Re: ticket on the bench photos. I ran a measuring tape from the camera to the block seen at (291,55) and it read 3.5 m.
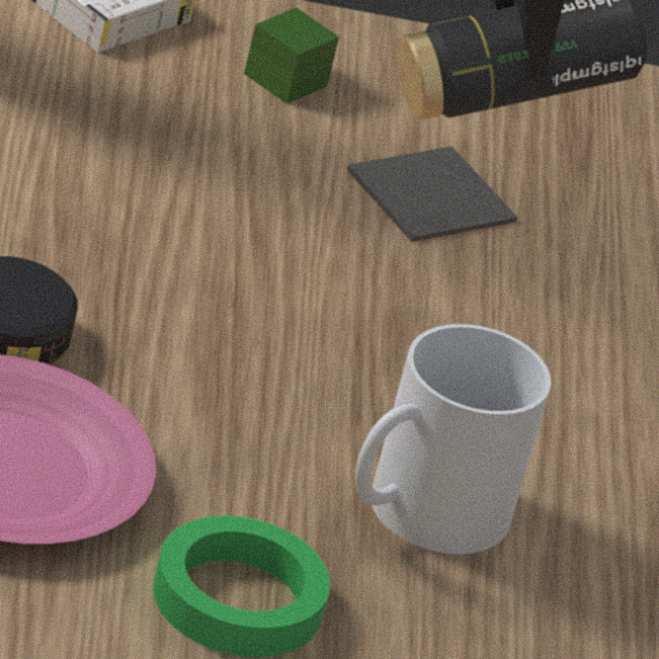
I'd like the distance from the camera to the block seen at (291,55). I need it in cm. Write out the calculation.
Depth ~ 350.0 cm, as given
So the depth is 350.0 cm.
